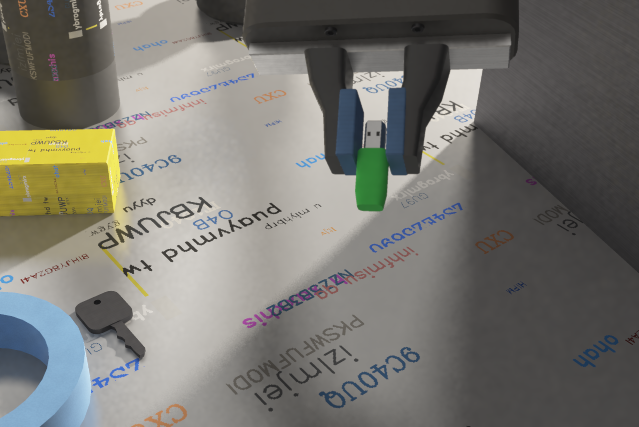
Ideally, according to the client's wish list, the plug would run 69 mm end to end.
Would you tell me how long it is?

about 36 mm

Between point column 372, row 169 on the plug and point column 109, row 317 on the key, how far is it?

about 197 mm

